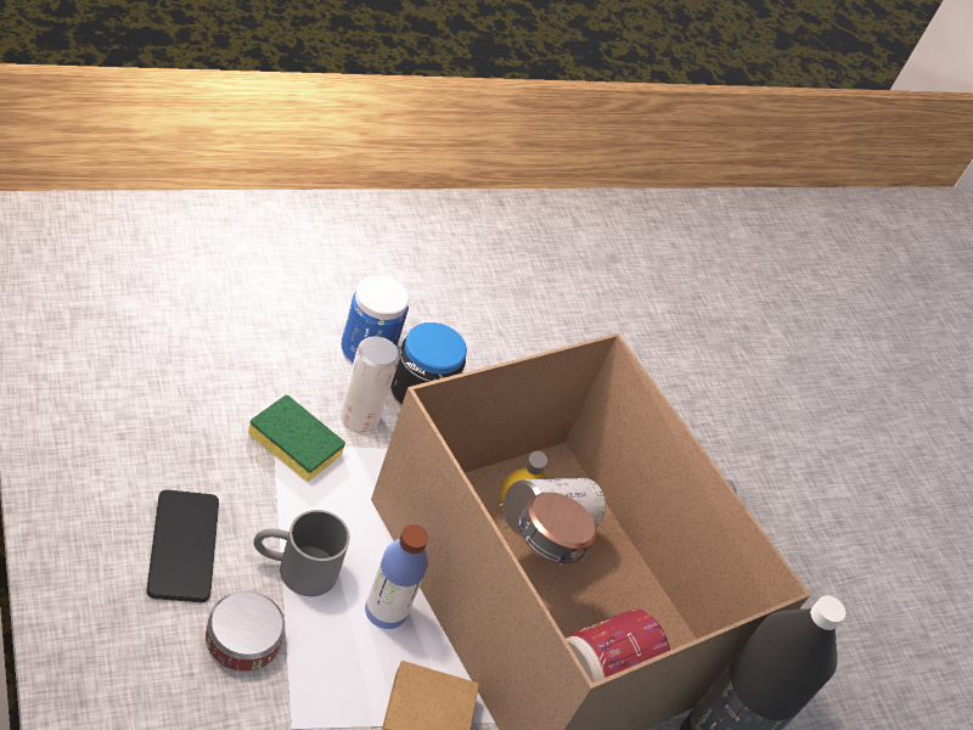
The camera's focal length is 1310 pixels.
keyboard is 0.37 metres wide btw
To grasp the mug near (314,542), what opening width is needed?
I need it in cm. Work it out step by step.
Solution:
Distance from the camera: about 151.3 cm
Edges: (279, 567), (350, 537)
Span in pixels = sqrt((350 - 279)^2 + (567 - 537)^2) = 77 px
Actual span = distance from the camera * span in pixels / focal length = 151.3 * 77 / 1310 = 8.9 cm
